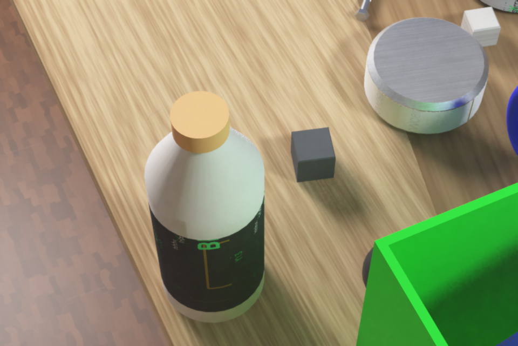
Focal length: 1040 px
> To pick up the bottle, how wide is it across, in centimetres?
6.4 cm
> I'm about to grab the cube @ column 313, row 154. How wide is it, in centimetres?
2.9 cm
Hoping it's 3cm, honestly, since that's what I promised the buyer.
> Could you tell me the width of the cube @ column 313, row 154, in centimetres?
2.9 cm
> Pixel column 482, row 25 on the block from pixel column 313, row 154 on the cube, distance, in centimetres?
17.3 cm
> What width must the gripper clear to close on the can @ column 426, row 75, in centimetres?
8.3 cm
